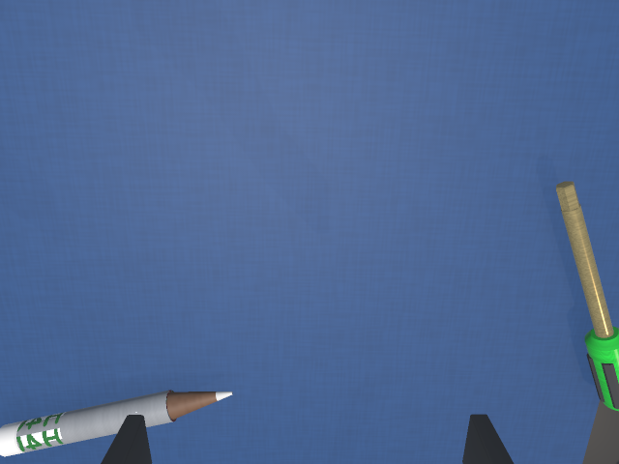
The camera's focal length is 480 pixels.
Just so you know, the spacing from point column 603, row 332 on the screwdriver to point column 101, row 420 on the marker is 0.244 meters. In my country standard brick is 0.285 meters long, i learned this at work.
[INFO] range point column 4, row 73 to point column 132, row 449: 0.154 meters
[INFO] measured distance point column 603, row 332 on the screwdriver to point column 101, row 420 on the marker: 0.244 meters
